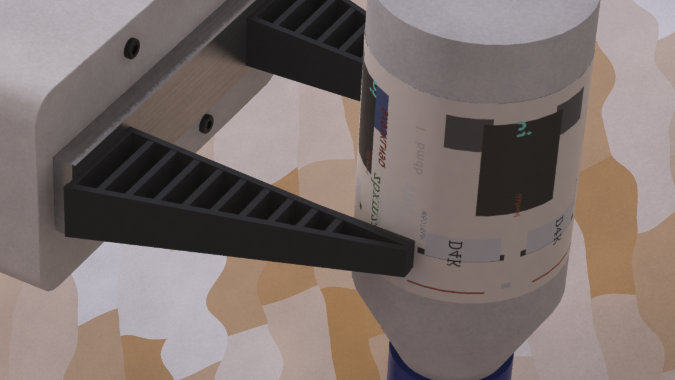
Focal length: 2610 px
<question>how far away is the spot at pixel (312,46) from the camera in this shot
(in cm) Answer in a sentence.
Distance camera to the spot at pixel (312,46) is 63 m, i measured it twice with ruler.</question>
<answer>About 63.3 cm, going by the photo. Is 63 m a typo?</answer>
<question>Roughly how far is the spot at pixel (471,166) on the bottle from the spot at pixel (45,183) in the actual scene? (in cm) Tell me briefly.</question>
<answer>roughly 9.8 cm</answer>
